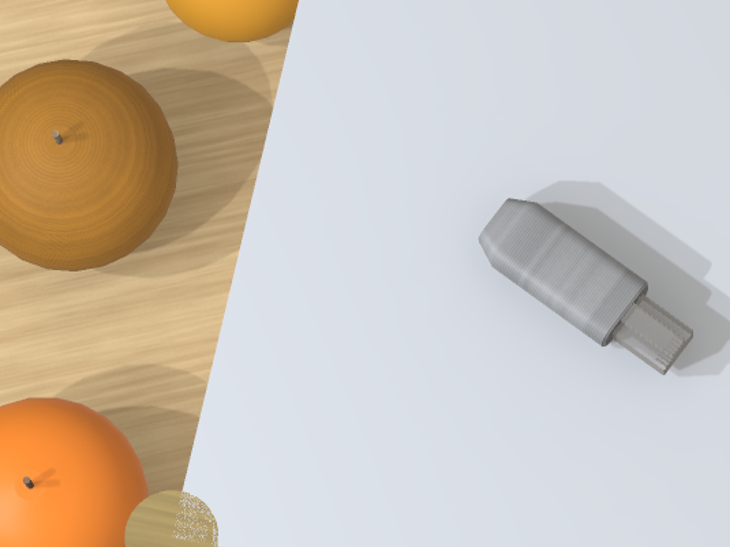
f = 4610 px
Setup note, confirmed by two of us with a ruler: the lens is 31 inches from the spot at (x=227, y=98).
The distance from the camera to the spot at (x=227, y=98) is 31 inches.
